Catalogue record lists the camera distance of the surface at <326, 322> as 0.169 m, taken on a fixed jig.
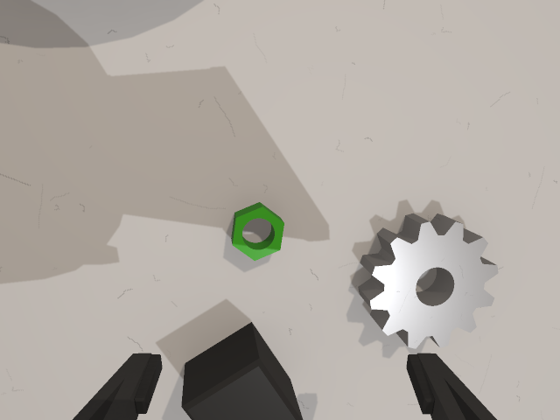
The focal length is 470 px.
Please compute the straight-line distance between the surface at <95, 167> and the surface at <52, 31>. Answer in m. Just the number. 0.041
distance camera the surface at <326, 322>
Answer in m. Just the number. 0.169
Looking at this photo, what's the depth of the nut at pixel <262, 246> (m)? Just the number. 0.154
